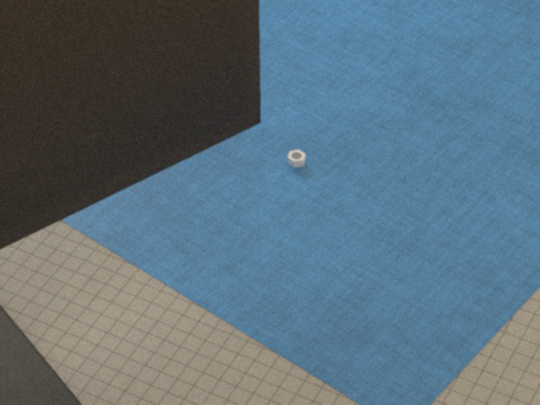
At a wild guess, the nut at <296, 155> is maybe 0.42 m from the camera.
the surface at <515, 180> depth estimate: 0.92 m
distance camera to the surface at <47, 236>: 0.89 m
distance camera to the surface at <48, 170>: 0.73 m
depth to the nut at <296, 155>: 0.93 m
